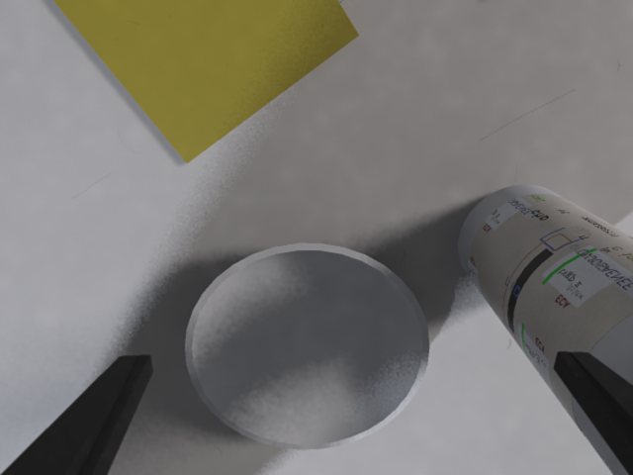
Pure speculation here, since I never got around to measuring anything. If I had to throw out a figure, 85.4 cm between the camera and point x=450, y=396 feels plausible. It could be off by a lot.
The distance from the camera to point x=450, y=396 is 24.8 cm.
